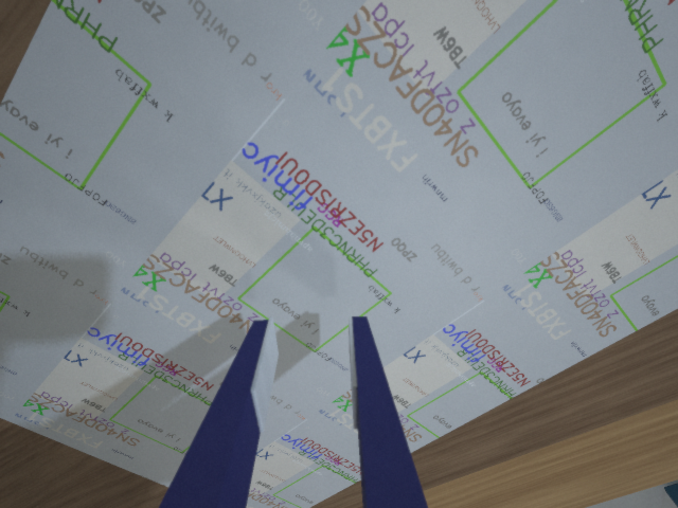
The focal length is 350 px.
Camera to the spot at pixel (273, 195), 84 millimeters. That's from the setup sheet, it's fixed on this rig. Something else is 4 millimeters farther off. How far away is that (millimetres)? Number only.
88
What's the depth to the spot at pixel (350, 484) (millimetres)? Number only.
149
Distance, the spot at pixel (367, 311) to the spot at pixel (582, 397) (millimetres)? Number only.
88
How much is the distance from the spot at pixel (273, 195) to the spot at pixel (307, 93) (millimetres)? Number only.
24
